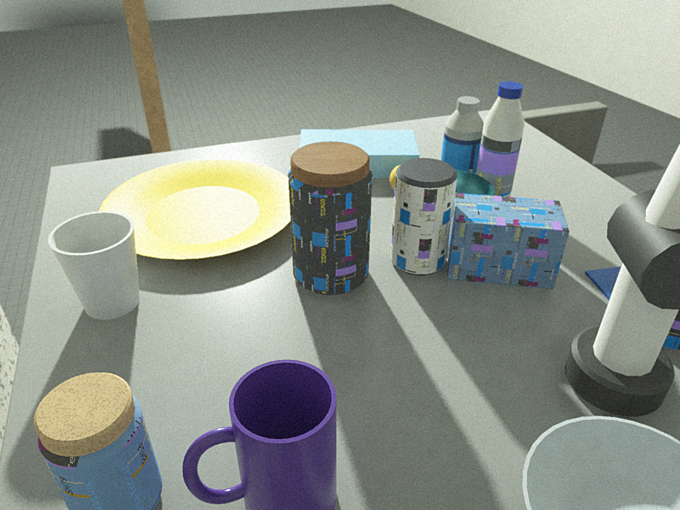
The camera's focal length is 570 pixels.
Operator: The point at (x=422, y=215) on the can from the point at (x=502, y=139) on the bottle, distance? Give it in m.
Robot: 0.205 m
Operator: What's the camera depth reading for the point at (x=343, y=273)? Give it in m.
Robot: 0.614 m
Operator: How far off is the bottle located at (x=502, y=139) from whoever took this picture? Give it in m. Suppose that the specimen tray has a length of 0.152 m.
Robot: 0.739 m
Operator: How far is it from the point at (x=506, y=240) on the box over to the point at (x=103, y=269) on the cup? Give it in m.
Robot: 0.416 m
